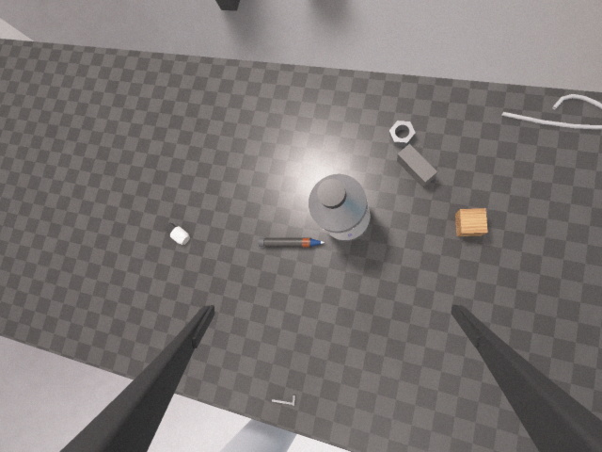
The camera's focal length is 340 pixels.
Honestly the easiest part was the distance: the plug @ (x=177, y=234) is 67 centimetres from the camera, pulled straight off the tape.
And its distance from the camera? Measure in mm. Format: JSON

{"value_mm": 670}

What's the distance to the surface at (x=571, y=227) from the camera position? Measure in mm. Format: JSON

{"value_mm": 520}

